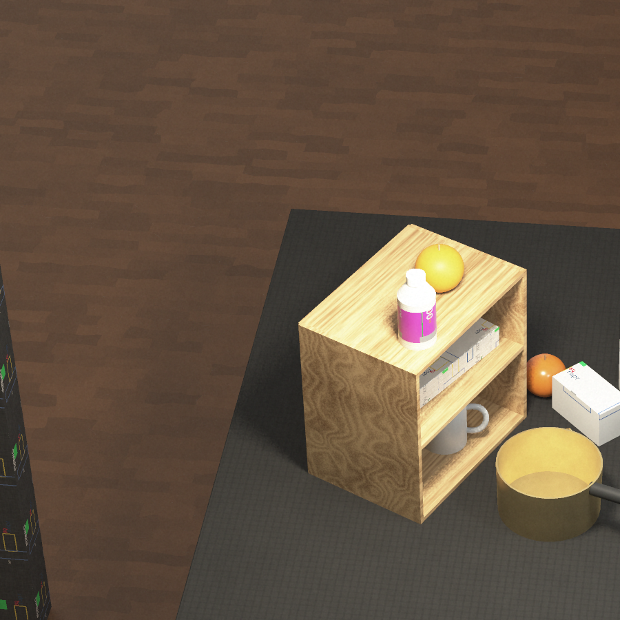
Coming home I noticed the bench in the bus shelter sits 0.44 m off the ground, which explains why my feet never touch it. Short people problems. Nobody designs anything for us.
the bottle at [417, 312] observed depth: 4.3 m.
